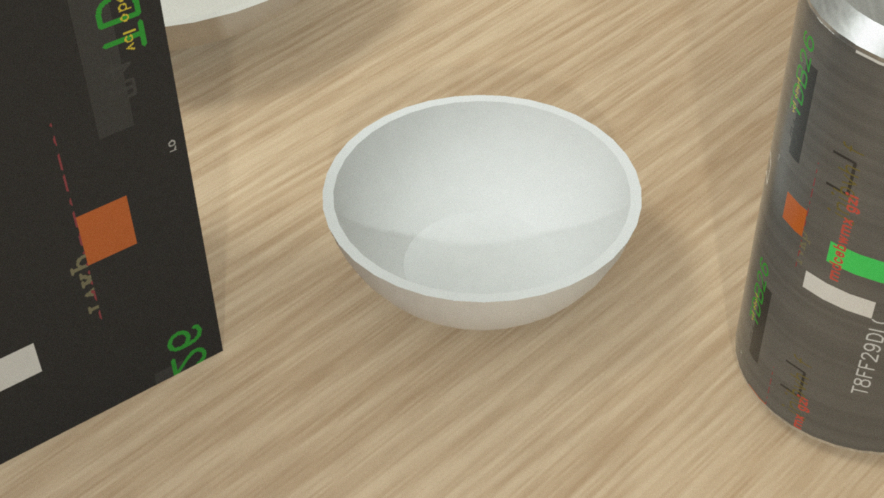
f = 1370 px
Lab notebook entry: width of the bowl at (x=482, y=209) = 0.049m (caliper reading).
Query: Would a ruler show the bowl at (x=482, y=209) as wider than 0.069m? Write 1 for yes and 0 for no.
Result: 0
